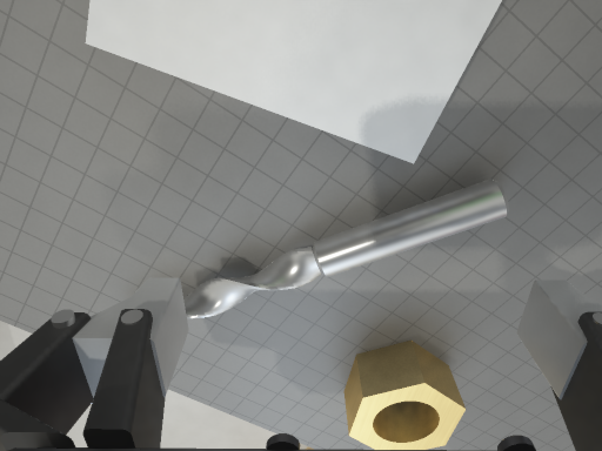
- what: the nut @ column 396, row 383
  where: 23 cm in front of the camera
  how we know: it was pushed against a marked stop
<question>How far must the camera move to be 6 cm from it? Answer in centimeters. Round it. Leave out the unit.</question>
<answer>17</answer>
